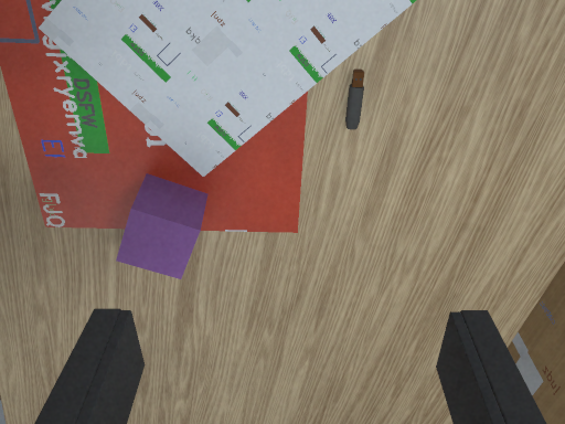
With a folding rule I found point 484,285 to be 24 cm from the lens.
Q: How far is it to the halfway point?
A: 12 cm
